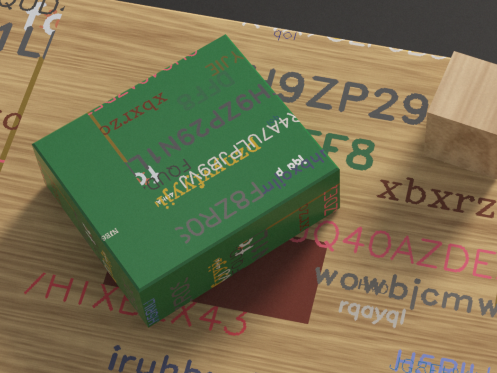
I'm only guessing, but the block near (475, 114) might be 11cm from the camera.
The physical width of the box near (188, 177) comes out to 8.5cm.
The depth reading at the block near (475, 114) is 51.2cm.
